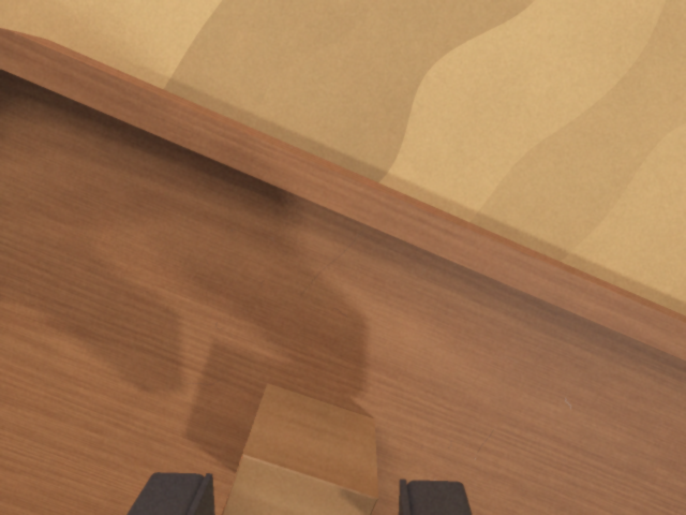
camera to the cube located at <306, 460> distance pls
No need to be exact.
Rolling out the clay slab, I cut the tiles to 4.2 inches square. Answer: 4 inches
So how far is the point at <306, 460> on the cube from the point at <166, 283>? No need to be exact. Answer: 2 inches
